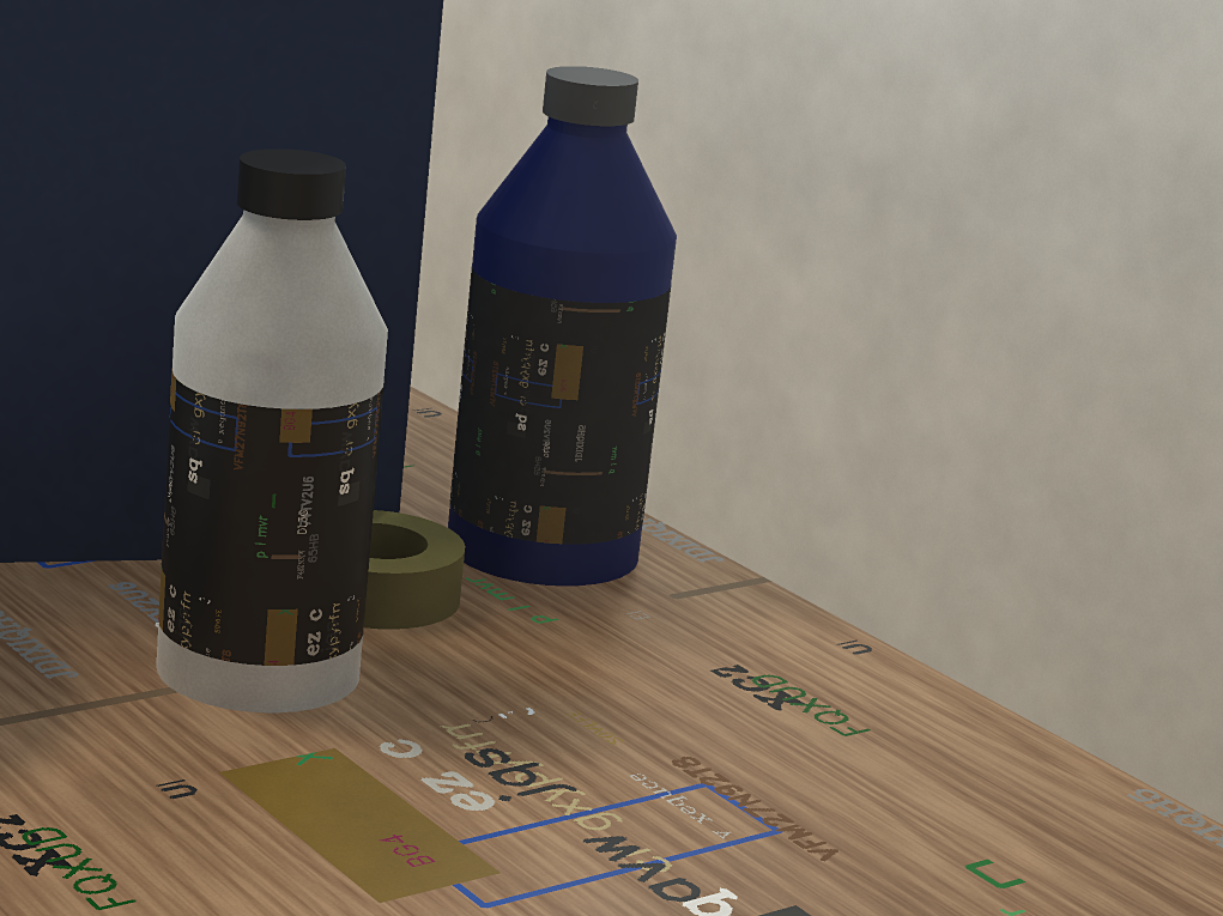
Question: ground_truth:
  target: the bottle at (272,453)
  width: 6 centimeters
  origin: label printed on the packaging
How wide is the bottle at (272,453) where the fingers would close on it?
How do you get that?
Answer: Real span = 6.0 cm (as stated)
There's nothing to calculate: the width is 6.0 cm.
